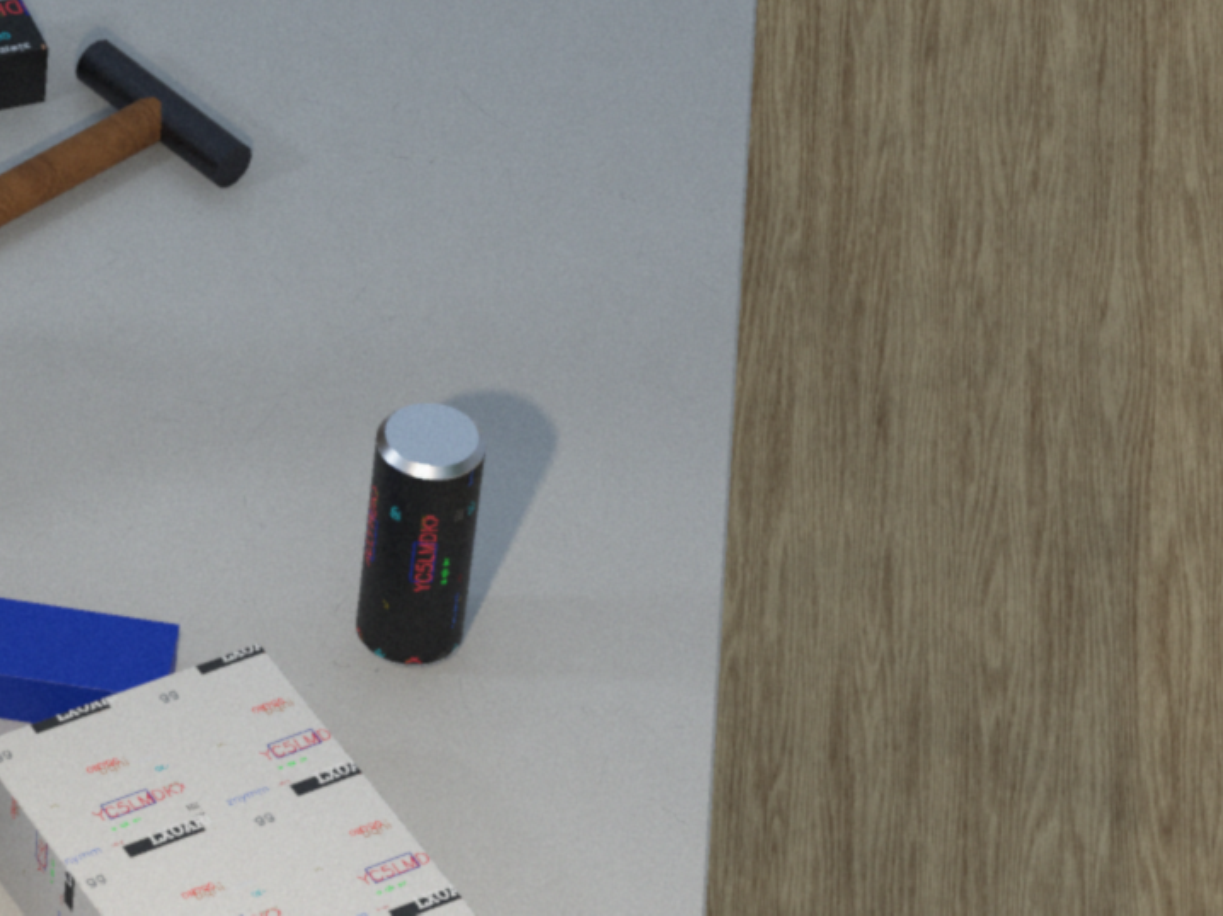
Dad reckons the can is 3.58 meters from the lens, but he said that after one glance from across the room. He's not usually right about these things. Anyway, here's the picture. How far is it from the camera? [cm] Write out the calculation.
True span ≈ 5.2 cm
Edges: (367, 528), (474, 540)
Span in the image = √((474 - 367)² + (540 - 528)²) = 108 px
Focal length ≈ 7230 px
Distance = focal length · true span / span in the image = 7230 · 5.2 / 108 = 348.1 cm
